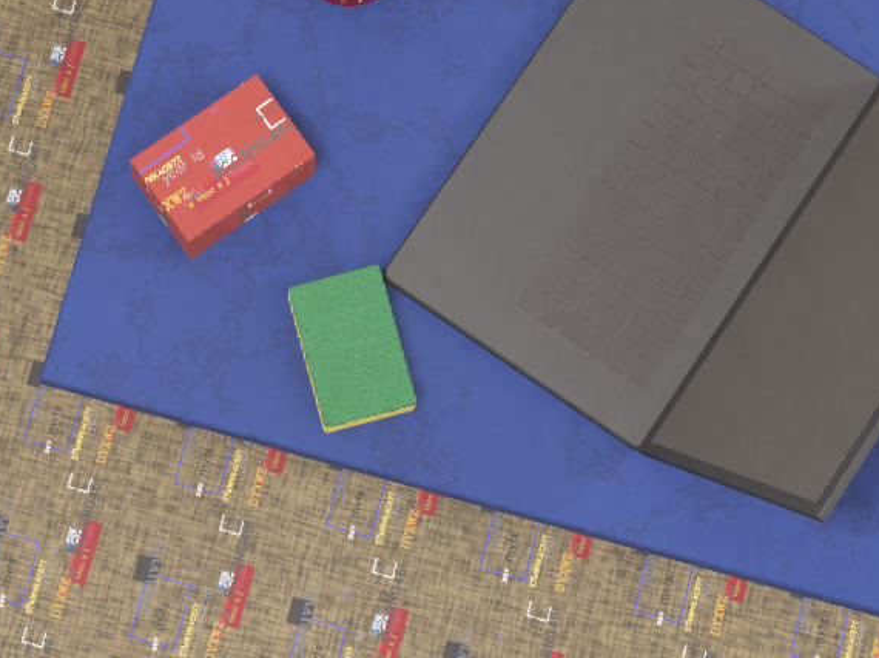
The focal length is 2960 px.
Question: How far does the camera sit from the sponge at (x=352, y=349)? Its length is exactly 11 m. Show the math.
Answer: 11 m can't be right, so I'll go by the picture.
Actual size: about 10.8 cm
Edge pixels: (333, 276), (371, 419)
Apparent size = sqrt((371 - 333)^2 + (419 - 276)^2) = 148 px
Distance = focal length * actual size / apparent size = 2960 * 10.8 / 148 = 216.0 cm
